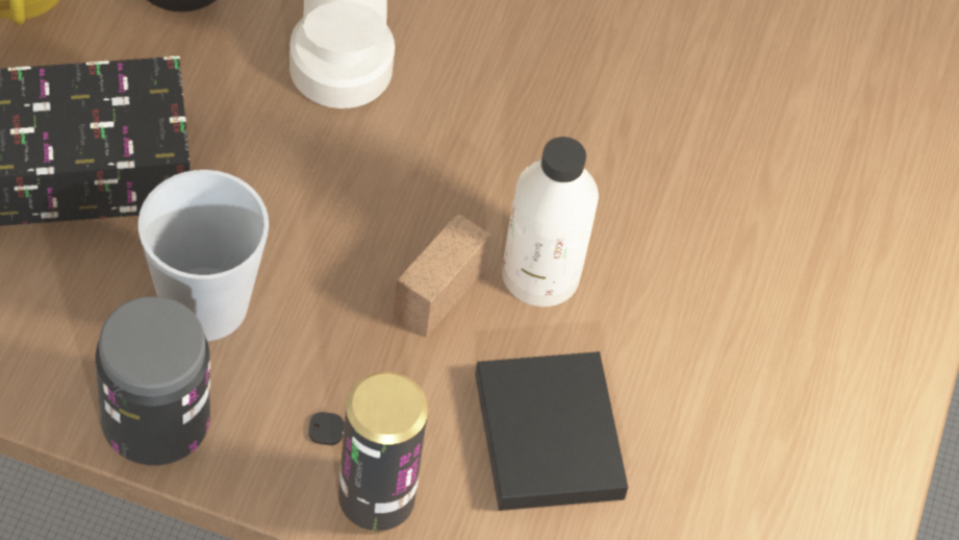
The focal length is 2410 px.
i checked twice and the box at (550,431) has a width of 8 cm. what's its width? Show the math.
Real size = 8.0 cm (as stated)
So the width is 8.0 cm.
